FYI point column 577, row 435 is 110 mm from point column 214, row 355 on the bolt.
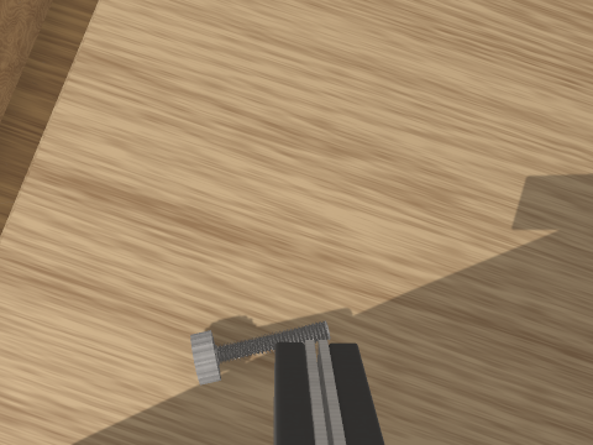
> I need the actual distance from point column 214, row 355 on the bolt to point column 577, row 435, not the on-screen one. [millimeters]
110
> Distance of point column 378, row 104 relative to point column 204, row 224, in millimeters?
67
